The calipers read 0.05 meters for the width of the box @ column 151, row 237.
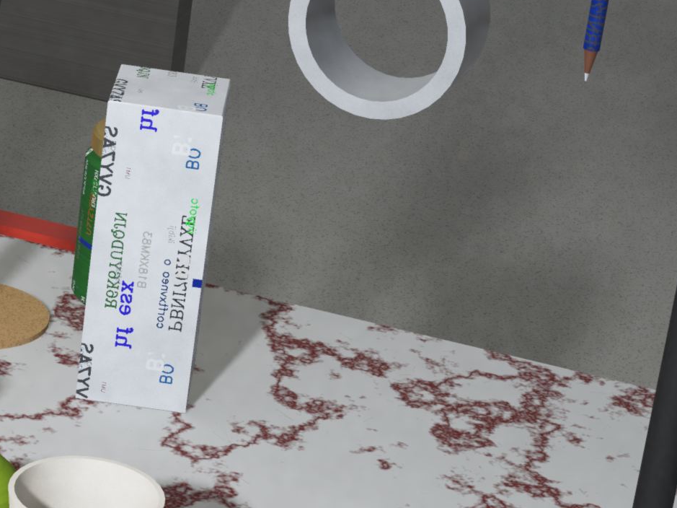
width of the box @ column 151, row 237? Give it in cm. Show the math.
Actual size: about 5.0 cm (given)
No estimate is needed, so the answer is 5.0 cm.
